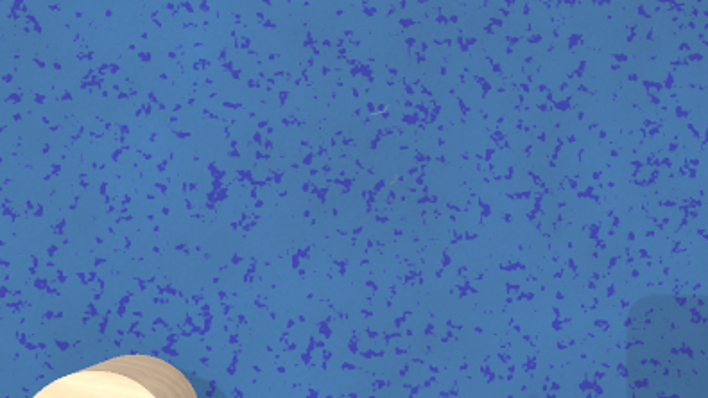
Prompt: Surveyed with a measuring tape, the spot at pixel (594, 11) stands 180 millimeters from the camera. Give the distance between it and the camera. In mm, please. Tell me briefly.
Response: The spot at pixel (594, 11) sits 180 millimeters from the camera.

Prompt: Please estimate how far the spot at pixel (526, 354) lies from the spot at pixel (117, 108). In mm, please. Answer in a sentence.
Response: As the crow flies, the spot at pixel (526, 354) to the spot at pixel (117, 108) is 113 millimeters.

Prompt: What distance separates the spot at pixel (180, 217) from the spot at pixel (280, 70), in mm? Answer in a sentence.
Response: The straight-line distance between the spot at pixel (180, 217) and the spot at pixel (280, 70) is 42 millimeters.

